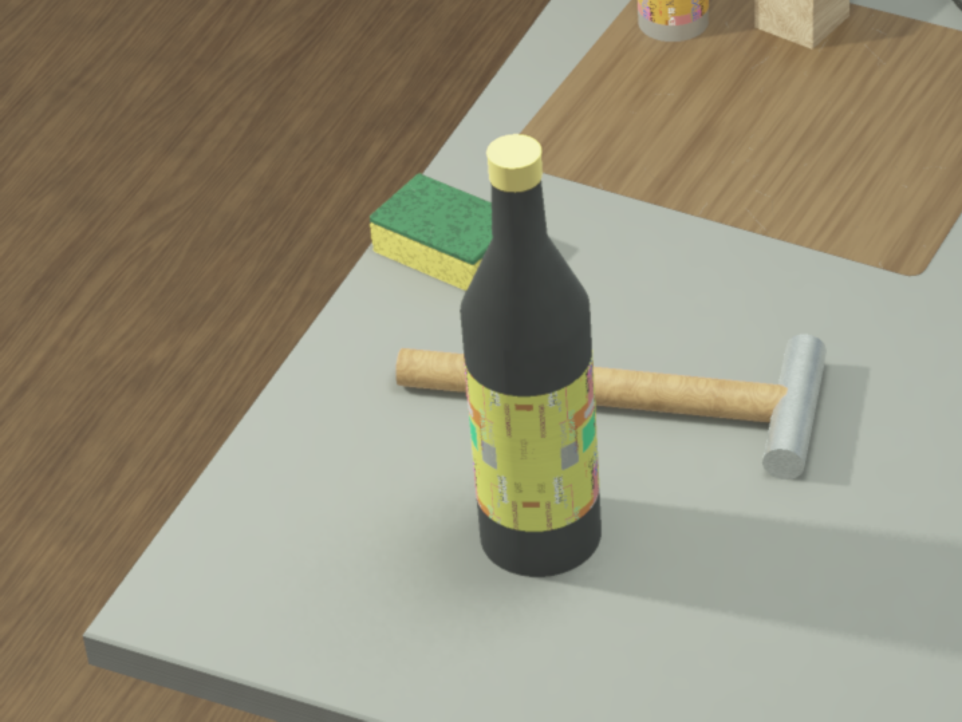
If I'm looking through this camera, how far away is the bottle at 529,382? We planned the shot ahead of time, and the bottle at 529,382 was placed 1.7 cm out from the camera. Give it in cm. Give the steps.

1.7 cm can't be right, so I'll go by the picture.
Actual span ≈ 7.4 cm
Opposite edges: (464, 359), (591, 352)
Span in pixels = √((591 − 464)² + (359 − 352)²) = 127 px
Focal length ≈ 3000 px
Depth = focal length × actual span / span in pixels = 3000 × 7.4 / 127 = 174.8 cm
